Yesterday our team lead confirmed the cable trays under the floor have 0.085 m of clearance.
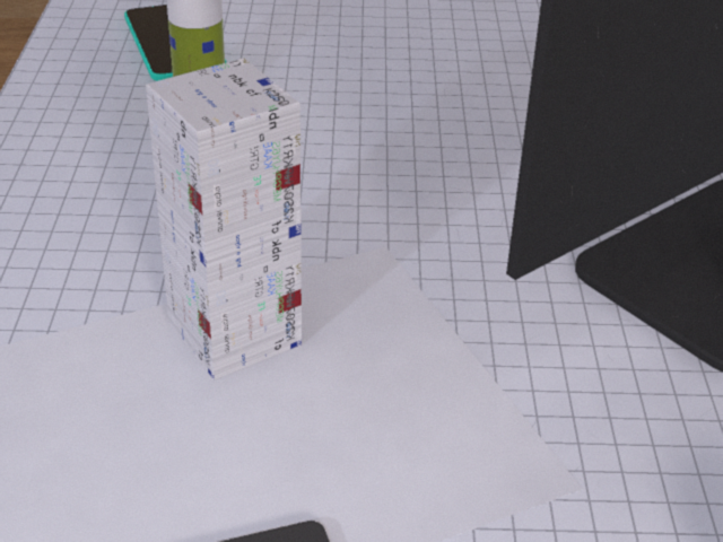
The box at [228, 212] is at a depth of 0.73 m.
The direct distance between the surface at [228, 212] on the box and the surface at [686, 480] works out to 0.34 m.
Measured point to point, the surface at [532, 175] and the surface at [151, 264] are 0.36 m apart.
